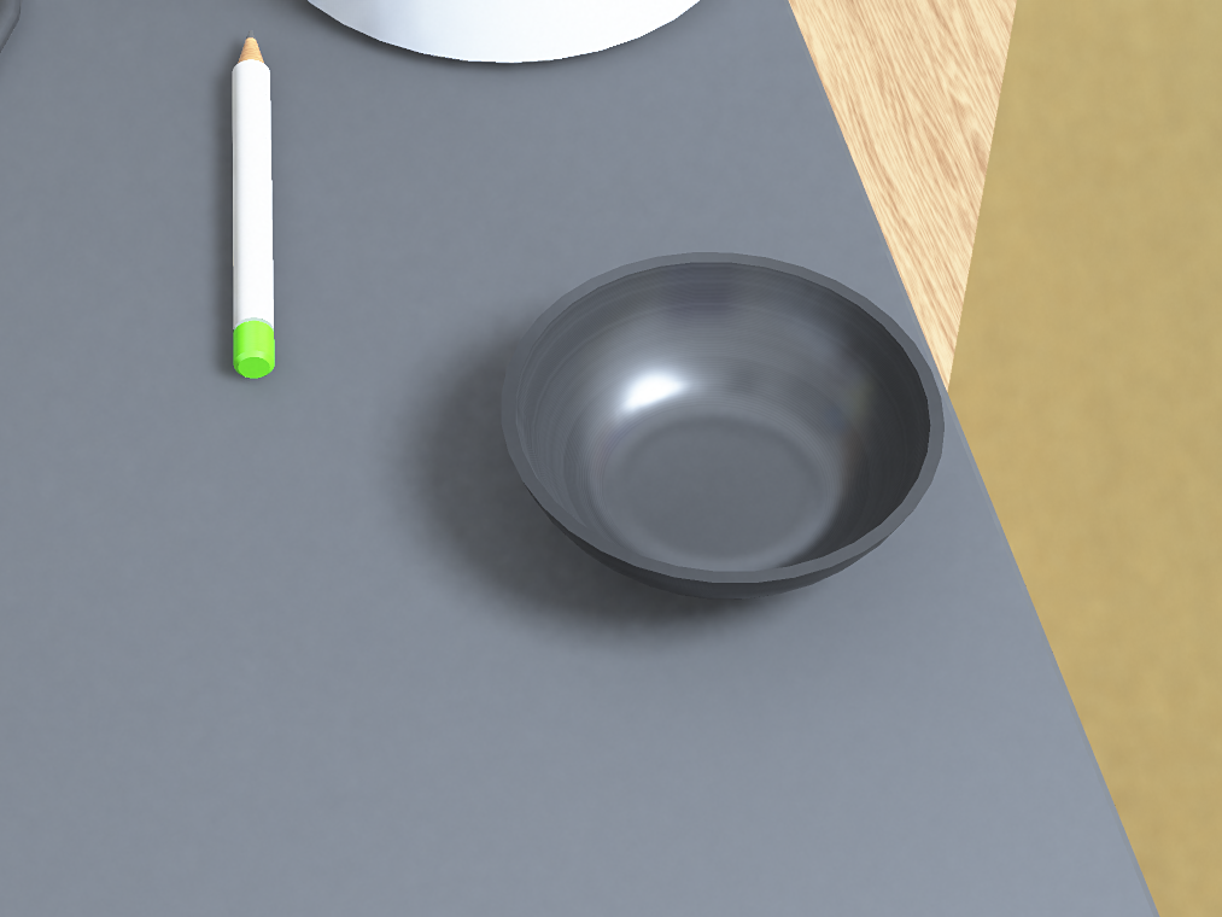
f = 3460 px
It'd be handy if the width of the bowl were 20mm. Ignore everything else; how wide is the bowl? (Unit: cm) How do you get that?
Distance ≈ 72.3 cm
Opposite edges: (502, 425), (943, 425)
Apparent size = 943 - 502 = 441 px
Actual size = distance * apparent size / focal length = 72.3 * 441 / 3460 = 9.2 cm
